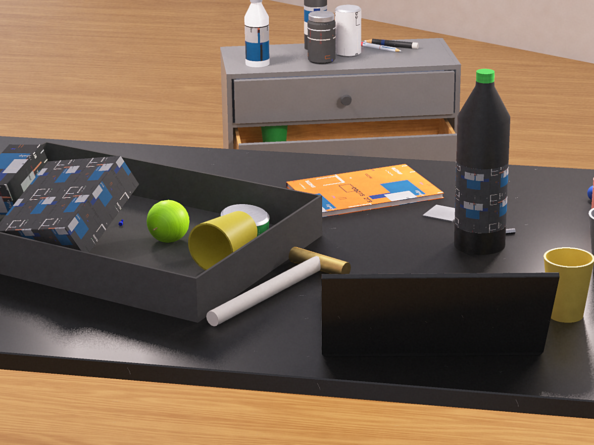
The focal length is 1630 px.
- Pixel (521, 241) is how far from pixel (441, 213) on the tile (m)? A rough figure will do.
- approximately 0.2m
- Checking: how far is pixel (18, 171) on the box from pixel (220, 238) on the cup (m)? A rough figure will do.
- approximately 0.4m
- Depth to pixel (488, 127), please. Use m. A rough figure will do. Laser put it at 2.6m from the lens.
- 2.6m
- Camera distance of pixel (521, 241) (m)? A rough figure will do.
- approximately 2.7m
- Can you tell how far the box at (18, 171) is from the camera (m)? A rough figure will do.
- approximately 2.8m
